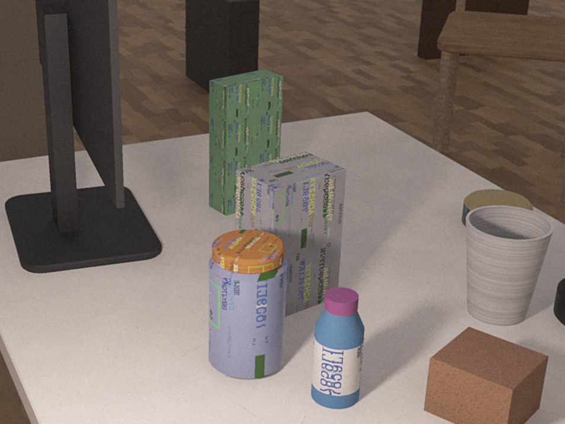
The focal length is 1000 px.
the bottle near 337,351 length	11.4 centimeters
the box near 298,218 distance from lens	102.2 centimeters
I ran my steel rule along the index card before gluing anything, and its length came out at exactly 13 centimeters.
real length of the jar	14.3 centimeters
